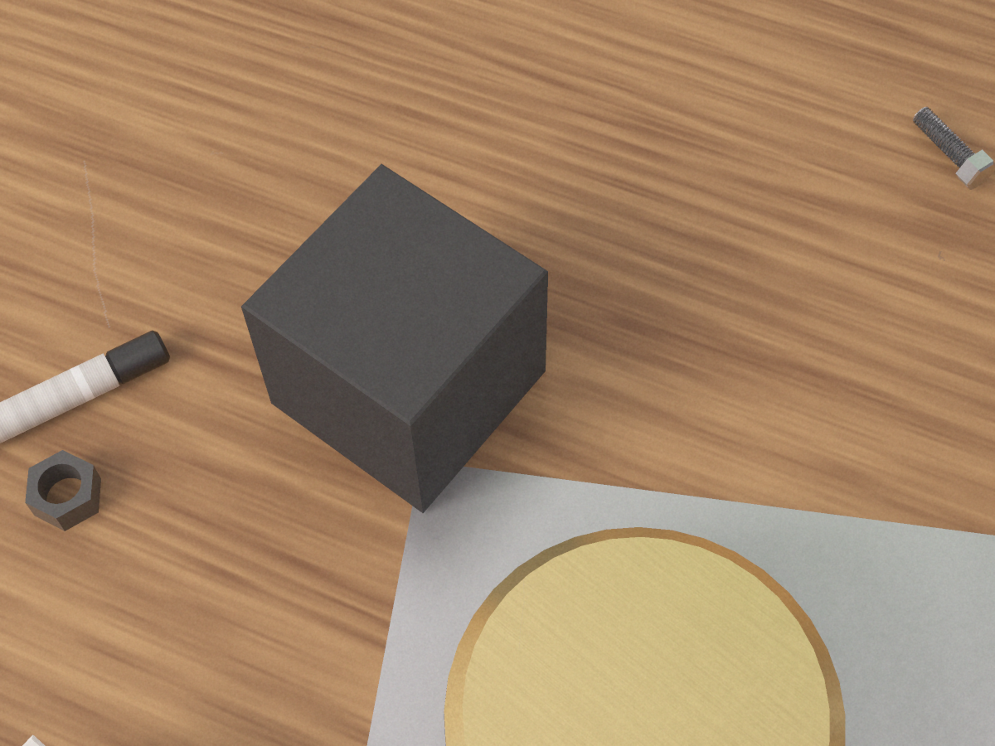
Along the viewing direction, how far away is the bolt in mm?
431

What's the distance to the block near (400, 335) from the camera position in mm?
355

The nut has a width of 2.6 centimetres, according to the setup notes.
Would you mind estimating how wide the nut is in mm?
26

